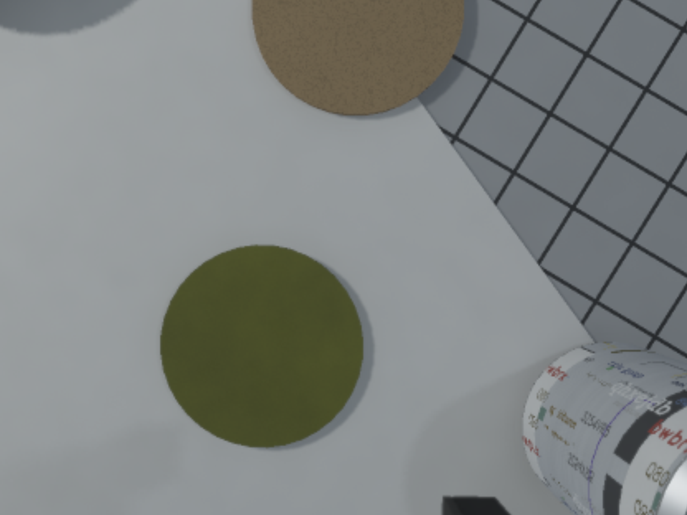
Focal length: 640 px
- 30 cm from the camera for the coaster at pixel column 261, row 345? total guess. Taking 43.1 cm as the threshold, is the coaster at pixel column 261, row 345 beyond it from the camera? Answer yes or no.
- No.
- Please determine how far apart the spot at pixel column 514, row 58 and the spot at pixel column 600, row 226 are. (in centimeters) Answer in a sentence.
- Going straight from the spot at pixel column 514, row 58 to the spot at pixel column 600, row 226 covers 8.2 cm.
